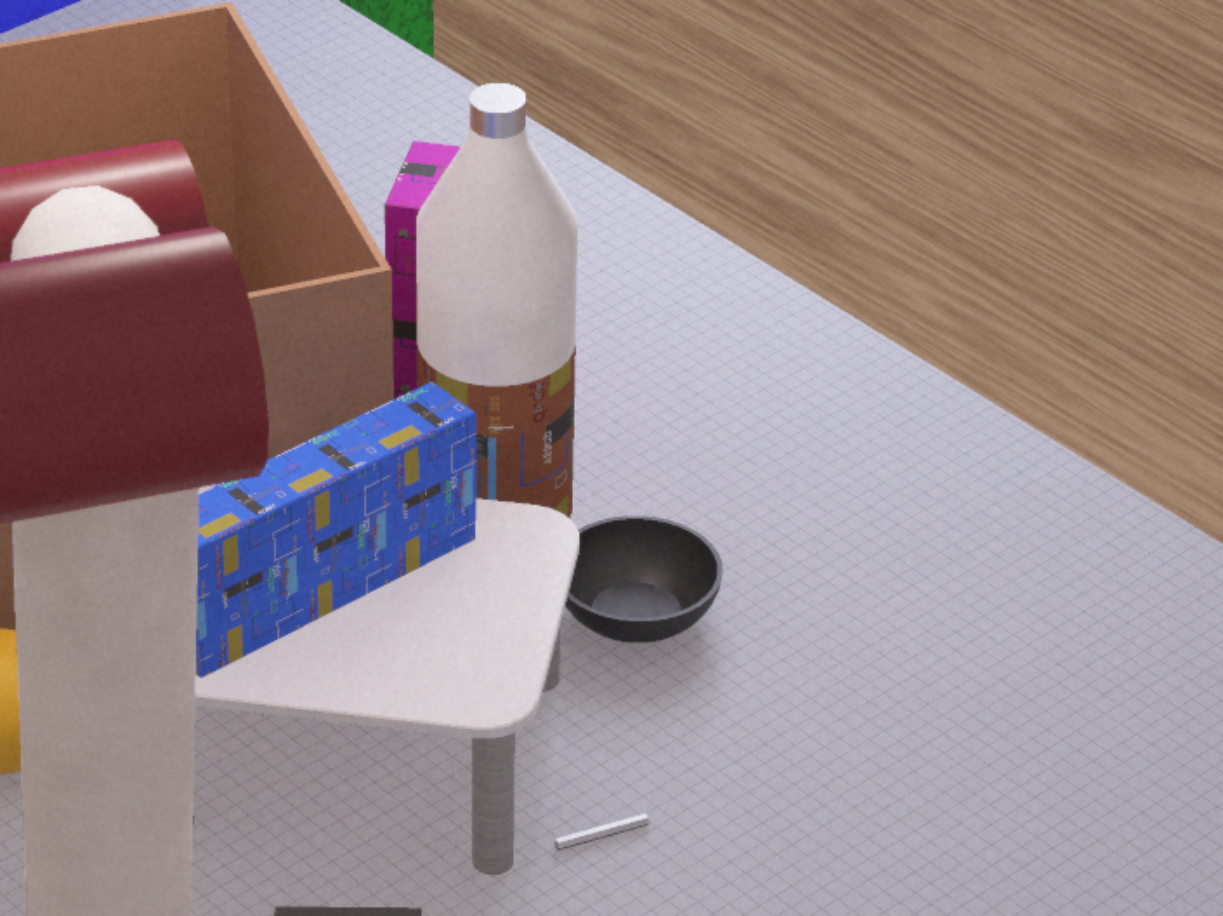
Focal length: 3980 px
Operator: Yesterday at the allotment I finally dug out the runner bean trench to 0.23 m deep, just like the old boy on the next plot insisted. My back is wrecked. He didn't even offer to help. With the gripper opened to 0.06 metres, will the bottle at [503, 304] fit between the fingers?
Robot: No
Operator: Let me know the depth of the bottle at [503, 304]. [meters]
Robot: Around 2.14 metres
